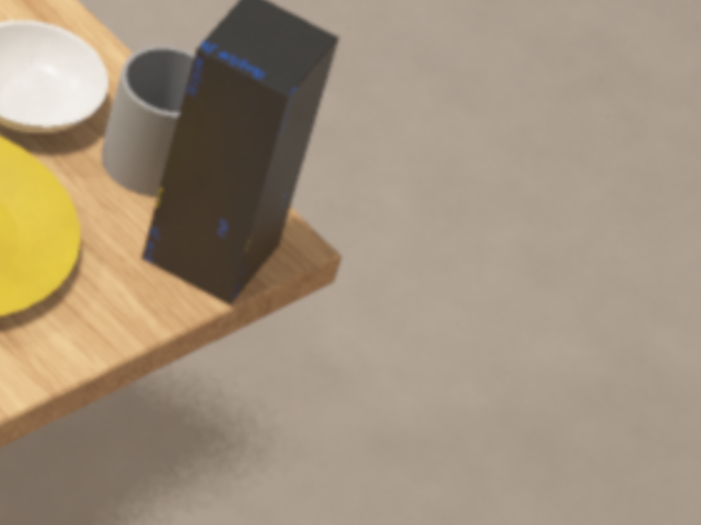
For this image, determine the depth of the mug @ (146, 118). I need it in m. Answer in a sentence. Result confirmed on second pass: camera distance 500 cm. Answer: Relative to the camera, the mug @ (146, 118) sits at a depth of 5 m.
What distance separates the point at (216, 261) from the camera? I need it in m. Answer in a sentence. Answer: The point at (216, 261) has a depth from the camera of 4.96 m.
